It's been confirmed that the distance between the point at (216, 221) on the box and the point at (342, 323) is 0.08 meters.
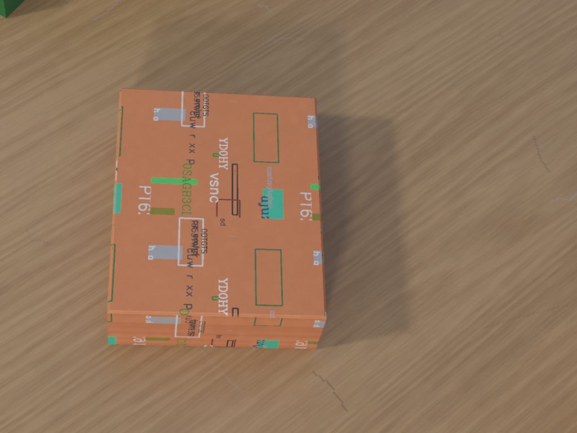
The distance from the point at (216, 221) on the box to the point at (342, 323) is 0.08 meters.
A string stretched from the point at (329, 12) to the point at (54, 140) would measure 0.17 meters.
